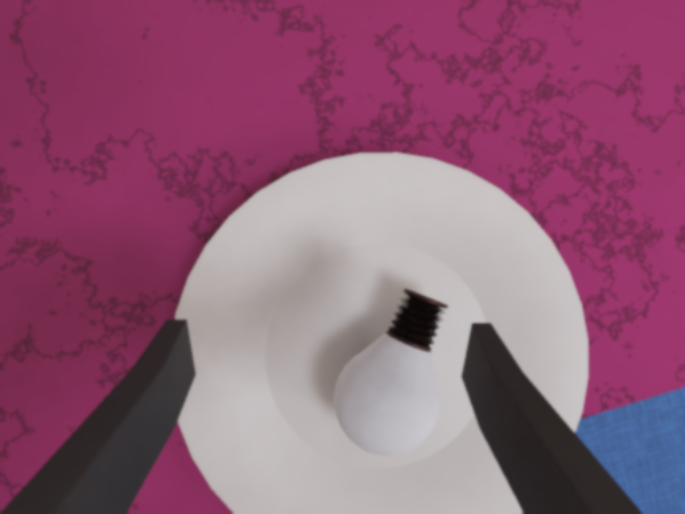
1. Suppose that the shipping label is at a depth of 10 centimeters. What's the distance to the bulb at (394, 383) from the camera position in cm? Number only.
21.5
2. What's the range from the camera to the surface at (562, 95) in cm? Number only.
27
